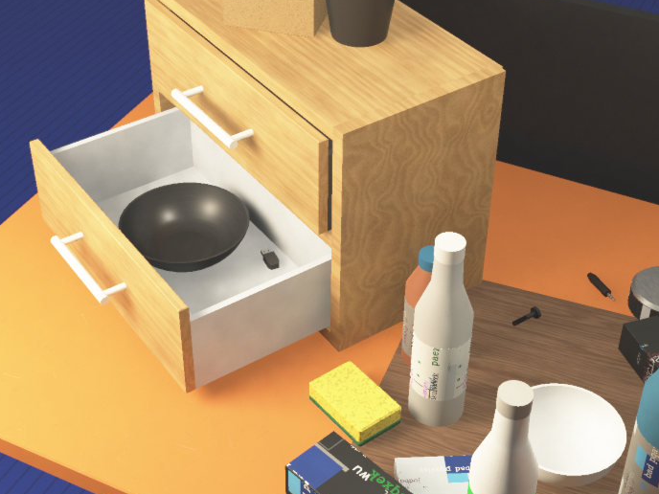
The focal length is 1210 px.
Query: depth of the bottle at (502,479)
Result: 105.7 cm
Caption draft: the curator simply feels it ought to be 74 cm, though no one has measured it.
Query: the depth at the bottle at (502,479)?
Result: 105.7 cm
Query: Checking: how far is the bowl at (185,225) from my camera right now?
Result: 152.4 cm
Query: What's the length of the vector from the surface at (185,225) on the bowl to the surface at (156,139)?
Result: 12.9 cm
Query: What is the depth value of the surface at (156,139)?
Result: 156.9 cm
